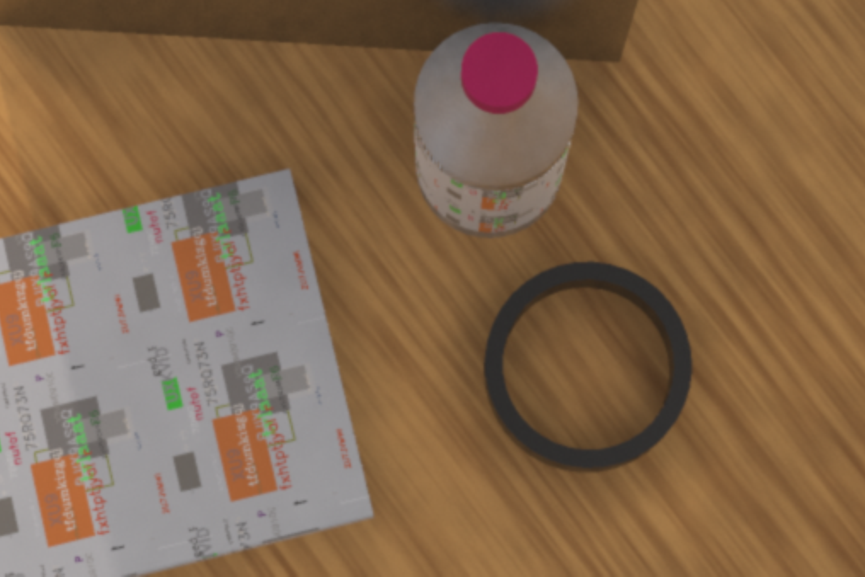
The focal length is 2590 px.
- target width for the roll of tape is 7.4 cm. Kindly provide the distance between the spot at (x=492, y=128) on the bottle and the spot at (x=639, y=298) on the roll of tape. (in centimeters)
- 16.1 cm
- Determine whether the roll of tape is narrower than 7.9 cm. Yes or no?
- no
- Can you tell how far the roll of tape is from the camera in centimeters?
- 115.7 cm
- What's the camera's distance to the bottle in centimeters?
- 103.1 cm
